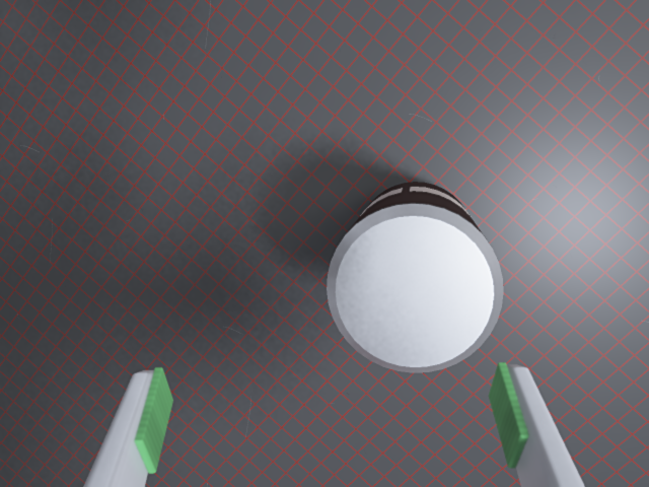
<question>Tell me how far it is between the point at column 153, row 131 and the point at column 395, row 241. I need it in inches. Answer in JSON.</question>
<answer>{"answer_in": 7.9}</answer>
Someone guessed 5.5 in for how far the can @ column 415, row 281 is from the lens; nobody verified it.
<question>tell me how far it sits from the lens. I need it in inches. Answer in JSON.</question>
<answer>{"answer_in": 7.9}</answer>
